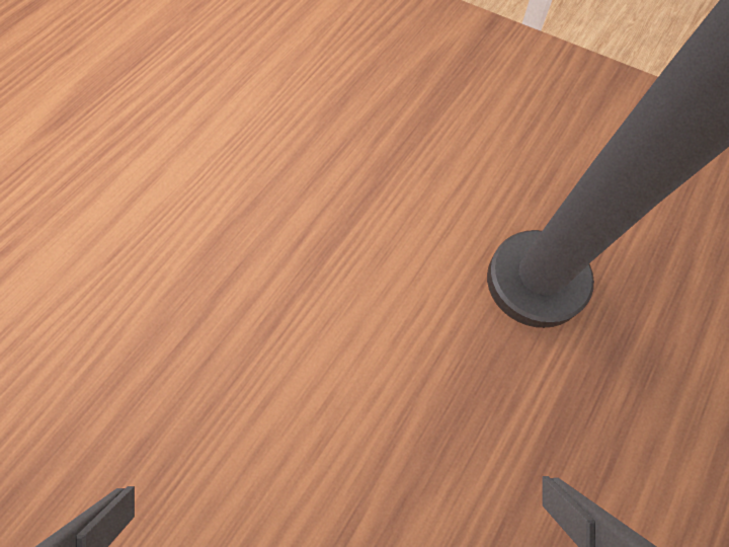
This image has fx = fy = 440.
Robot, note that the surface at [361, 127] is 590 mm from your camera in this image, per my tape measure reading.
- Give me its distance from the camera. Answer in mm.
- 590 mm.
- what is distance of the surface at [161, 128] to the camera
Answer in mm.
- Roughly 601 mm.
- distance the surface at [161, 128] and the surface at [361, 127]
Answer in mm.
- Roughly 274 mm.
